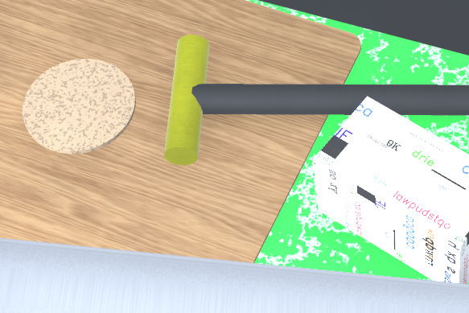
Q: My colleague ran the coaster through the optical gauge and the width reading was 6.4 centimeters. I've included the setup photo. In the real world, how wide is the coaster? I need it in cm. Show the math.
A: True span = 6.4 cm, as given
So the width is 6.4 cm.
